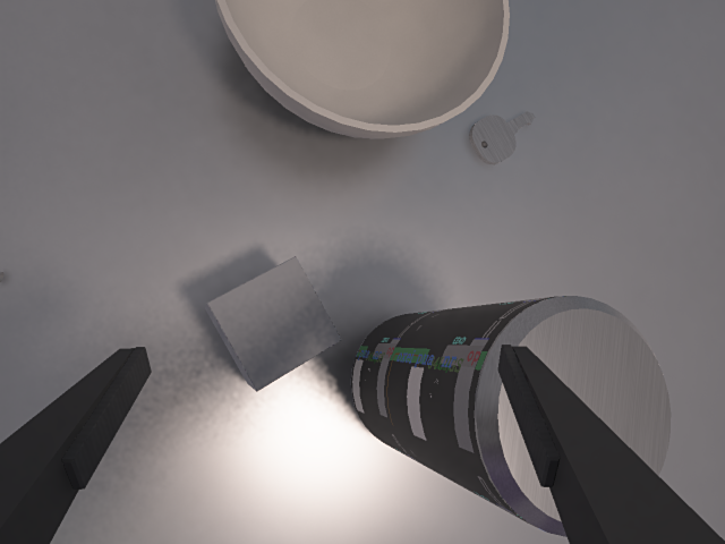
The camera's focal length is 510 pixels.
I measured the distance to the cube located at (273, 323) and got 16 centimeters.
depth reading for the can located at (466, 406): 11 centimeters
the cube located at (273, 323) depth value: 16 centimeters
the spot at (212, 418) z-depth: 18 centimeters
